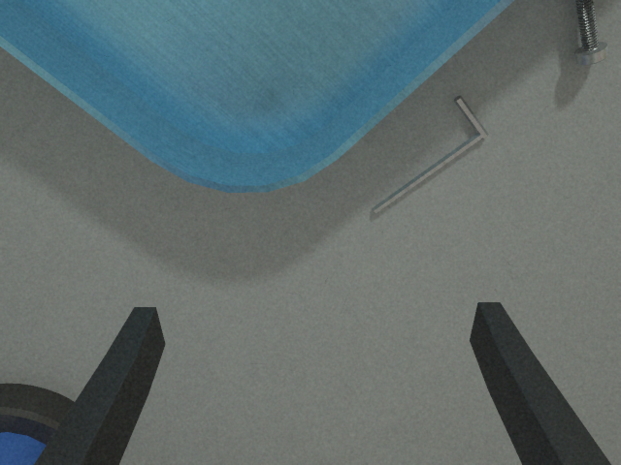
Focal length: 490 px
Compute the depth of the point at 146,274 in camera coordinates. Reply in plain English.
The camera is separated from the point at 146,274 by 10.3 in.
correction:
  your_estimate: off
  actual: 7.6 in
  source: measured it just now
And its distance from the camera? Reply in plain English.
The camera is separated from the point at 146,274 by 7.6 in.
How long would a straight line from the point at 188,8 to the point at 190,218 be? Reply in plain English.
Between the point at 188,8 and the point at 190,218, the distance is 2.8 in.
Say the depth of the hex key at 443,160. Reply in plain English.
Seen from the camera, the hex key at 443,160 lies at a depth of 6.5 in.
